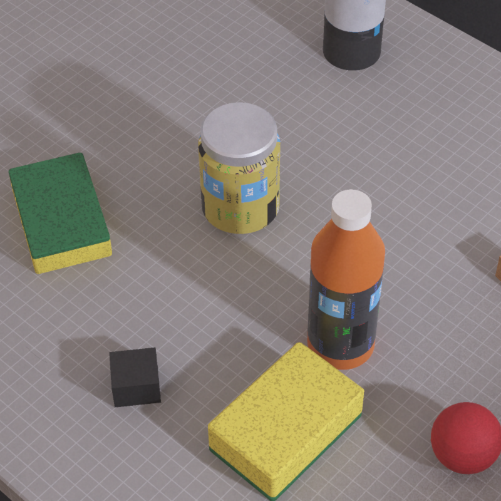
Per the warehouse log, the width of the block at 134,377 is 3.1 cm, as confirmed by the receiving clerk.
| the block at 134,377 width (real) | 3.1 cm |
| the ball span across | 4.5 cm |
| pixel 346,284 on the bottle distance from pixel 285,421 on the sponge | 9.7 cm |
